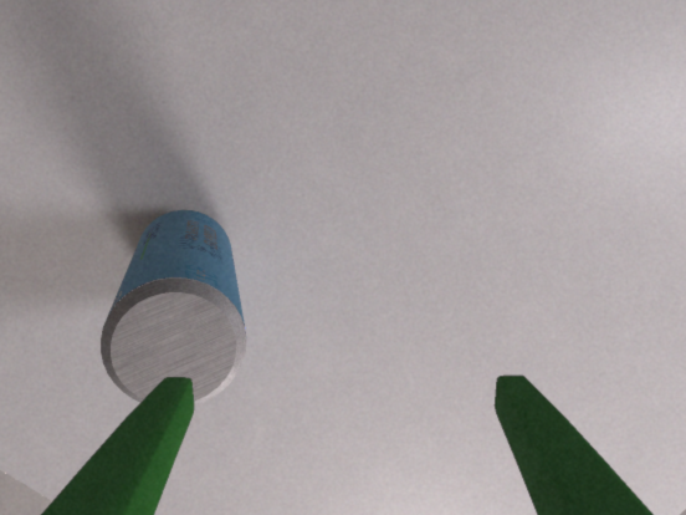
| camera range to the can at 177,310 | 0.213 metres |
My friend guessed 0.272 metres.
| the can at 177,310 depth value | 0.213 metres |
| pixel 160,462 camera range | 0.084 metres |
